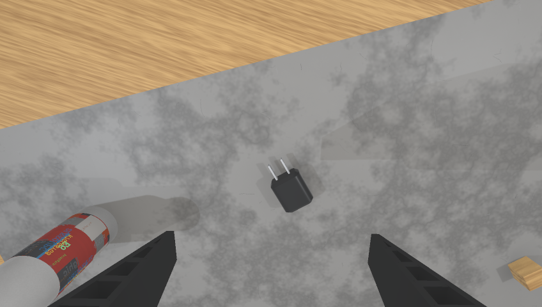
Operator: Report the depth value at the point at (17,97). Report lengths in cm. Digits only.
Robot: 24.6
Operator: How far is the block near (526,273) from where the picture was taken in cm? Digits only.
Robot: 27.2
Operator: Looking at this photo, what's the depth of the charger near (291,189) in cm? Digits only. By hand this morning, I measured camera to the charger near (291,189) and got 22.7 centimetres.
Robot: 22.7
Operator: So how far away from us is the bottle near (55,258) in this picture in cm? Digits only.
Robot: 18.9
